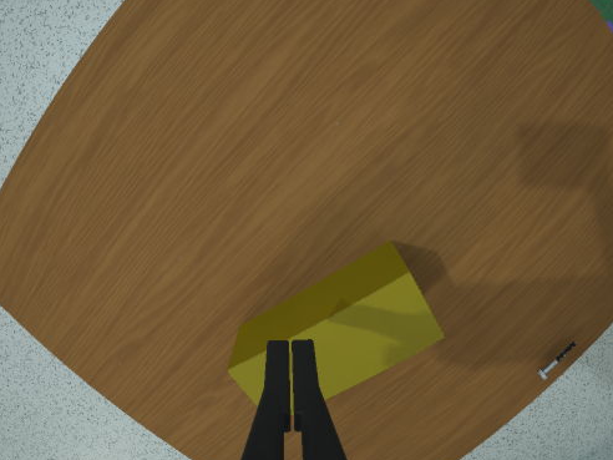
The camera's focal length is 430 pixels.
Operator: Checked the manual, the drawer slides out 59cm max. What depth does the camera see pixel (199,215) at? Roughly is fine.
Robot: Roughly 23cm
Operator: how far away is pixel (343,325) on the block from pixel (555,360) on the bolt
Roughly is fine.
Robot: Roughly 17cm
